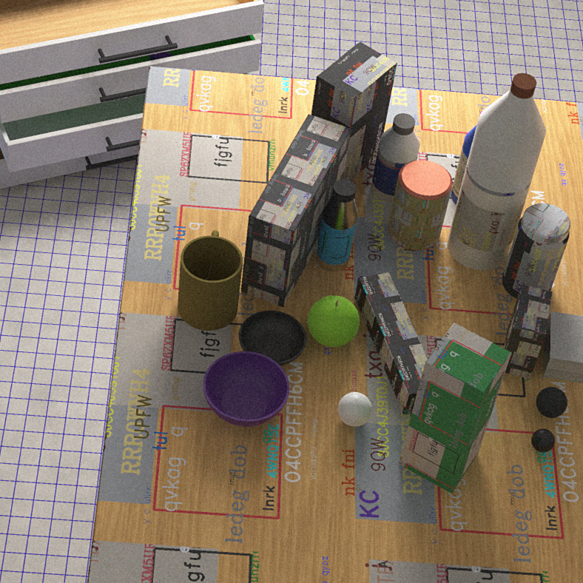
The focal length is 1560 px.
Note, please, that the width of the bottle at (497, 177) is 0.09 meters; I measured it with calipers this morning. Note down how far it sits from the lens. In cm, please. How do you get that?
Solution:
Actual span = 9.0 cm (given)
Opposite edges: (467, 162), (531, 180)
Span in pixels = √((531 - 467)² + (180 - 162)²) = 66 px
Distance from the camera = focal length × actual span / span in pixels = 1560 × 9.0 / 66 = 212.7 cm
